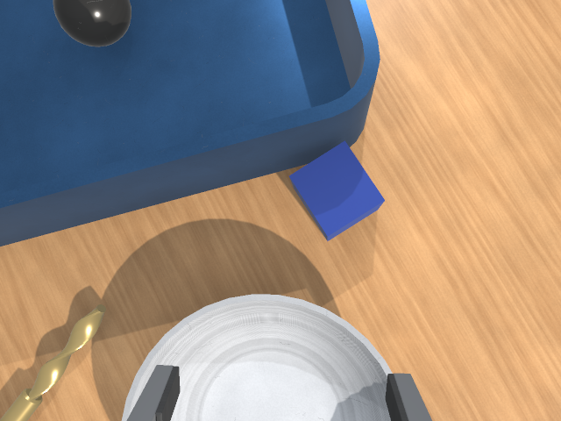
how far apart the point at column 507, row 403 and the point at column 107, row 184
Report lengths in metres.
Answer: 0.233m.
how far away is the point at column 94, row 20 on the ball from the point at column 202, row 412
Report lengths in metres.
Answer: 0.225m.
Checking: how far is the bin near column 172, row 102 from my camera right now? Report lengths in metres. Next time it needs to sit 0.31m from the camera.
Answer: 0.295m.
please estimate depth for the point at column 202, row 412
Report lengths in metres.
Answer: 0.268m.
